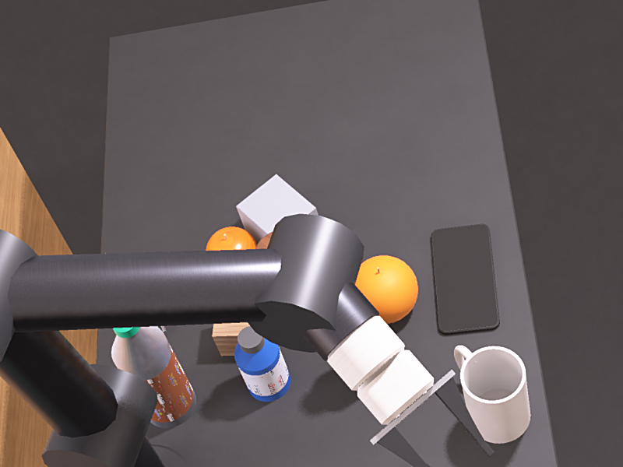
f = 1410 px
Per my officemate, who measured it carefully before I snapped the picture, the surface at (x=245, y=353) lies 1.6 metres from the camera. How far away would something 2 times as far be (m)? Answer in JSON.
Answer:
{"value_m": 3.2}
